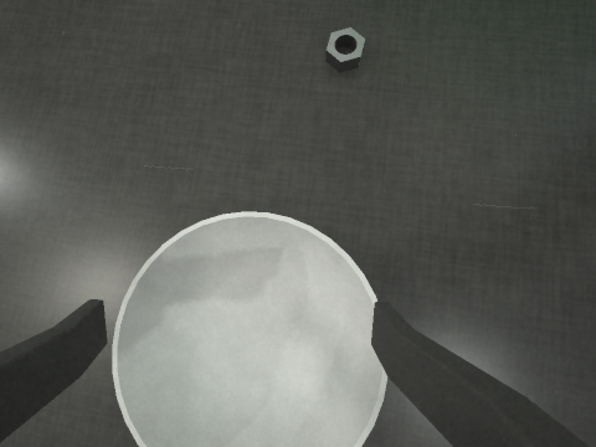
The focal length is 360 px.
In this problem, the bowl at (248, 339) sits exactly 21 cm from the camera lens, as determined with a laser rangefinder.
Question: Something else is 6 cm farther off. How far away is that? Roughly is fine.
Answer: 27 cm

